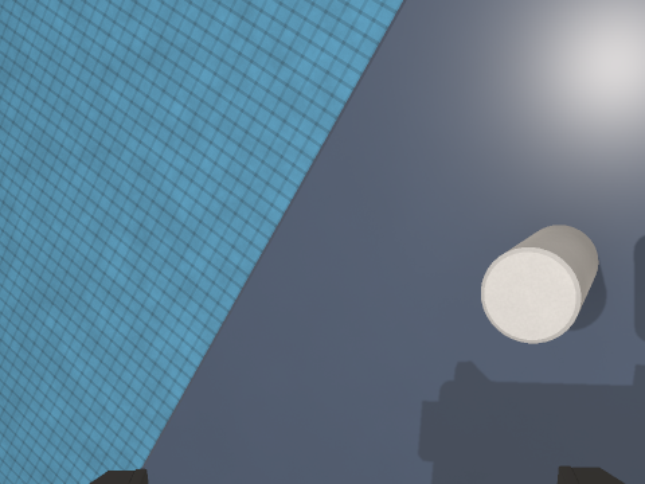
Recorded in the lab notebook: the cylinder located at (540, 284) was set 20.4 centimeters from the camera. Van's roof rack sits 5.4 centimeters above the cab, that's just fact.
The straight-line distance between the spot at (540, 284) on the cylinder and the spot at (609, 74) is 10.4 centimeters.
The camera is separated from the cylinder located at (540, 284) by 20.4 centimeters.
